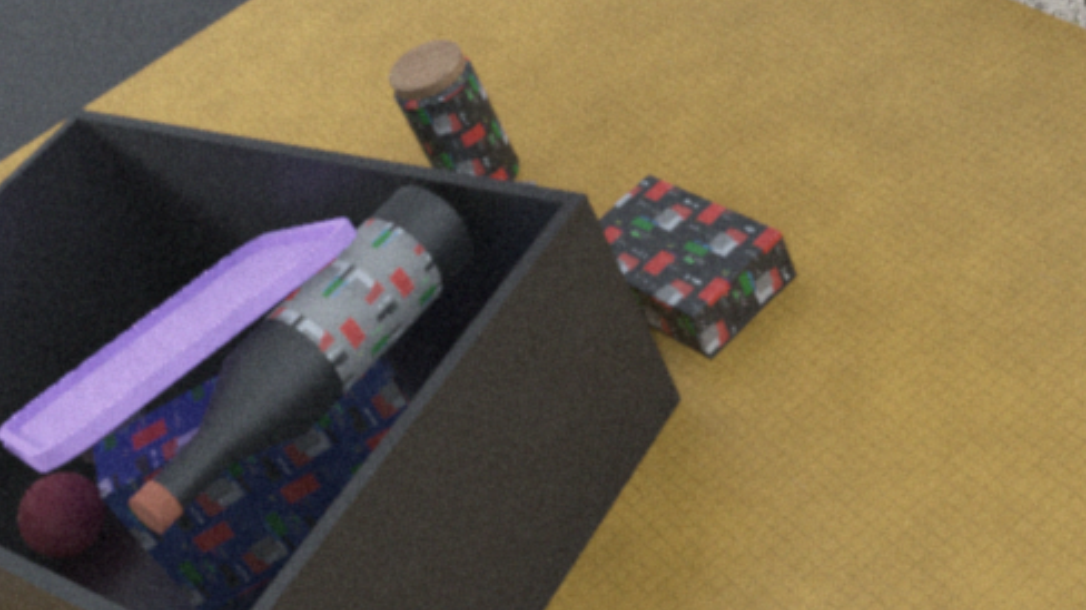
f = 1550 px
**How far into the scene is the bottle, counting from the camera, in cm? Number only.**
105.1

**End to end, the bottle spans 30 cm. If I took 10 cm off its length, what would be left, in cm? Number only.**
20

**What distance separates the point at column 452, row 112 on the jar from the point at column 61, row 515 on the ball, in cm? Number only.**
47.4

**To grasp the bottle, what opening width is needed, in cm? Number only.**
7.2

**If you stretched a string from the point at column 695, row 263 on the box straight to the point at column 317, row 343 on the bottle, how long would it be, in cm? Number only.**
32.7

